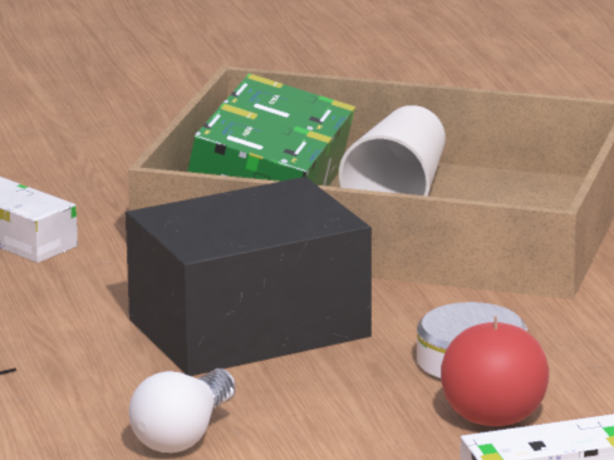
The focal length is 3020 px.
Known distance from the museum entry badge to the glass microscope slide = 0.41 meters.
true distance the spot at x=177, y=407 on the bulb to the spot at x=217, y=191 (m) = 0.36
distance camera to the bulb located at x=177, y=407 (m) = 2.18
